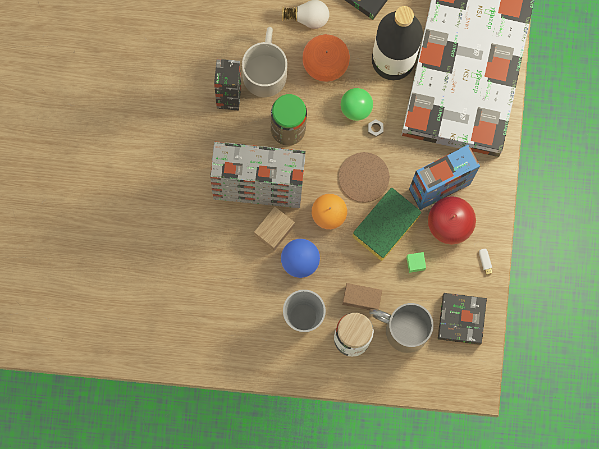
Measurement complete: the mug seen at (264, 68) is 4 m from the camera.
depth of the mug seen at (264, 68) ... 4 m
